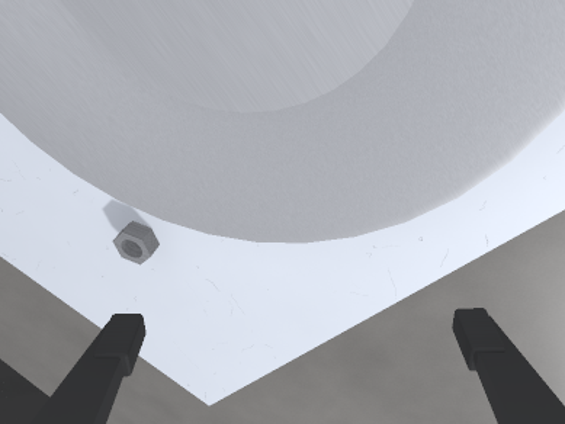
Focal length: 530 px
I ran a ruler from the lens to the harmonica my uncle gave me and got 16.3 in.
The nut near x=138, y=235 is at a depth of 8.9 in.
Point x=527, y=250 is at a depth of 7.2 in.
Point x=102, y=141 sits 7.6 in from the camera.
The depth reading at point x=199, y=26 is 6.4 in.
